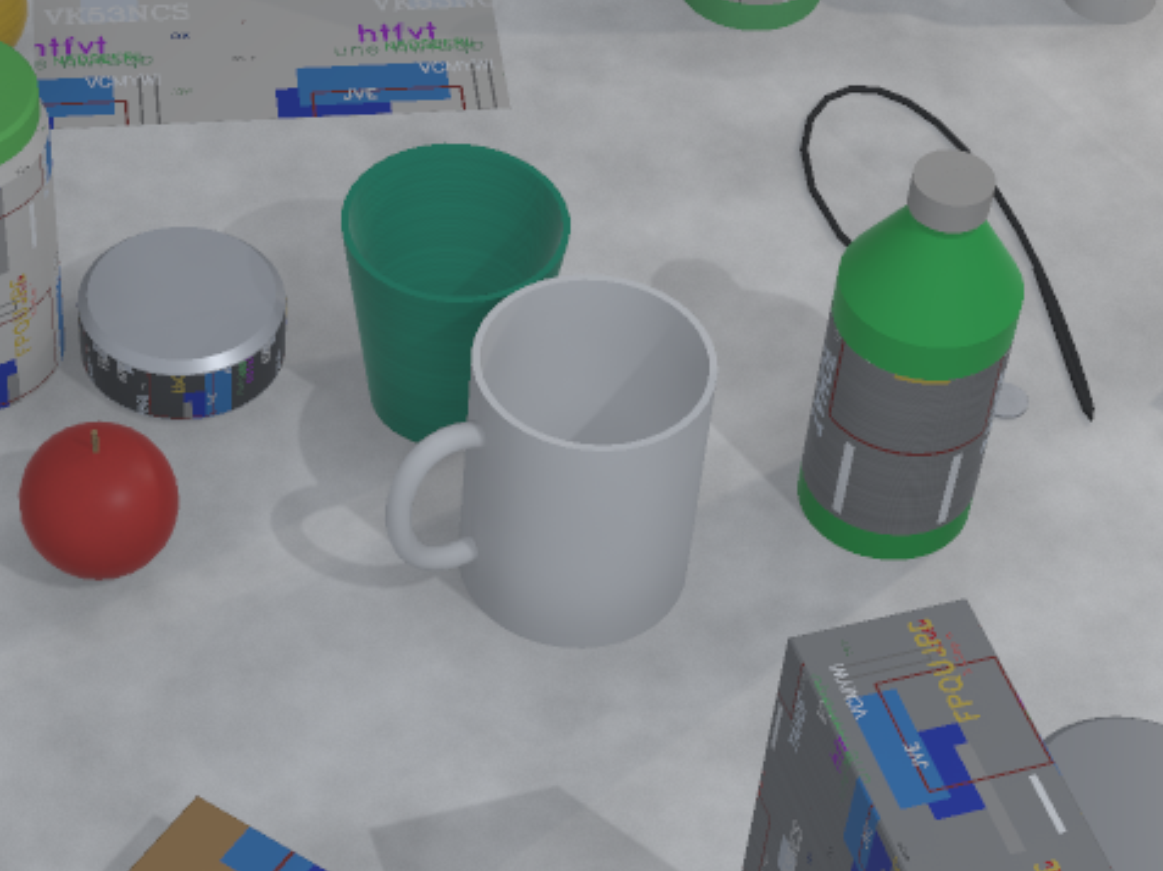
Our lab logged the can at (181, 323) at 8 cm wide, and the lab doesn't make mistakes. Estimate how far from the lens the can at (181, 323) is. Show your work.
Real size = 8.0 cm (given)
Opposite edges: (79, 324), (284, 324)
Apparent size = 284 − 79 = 205 px
Focal length ≈ 3210 px
Distance from the camera = focal length × real size / apparent size = 3210 × 8.0 / 205 = 125.3 cm
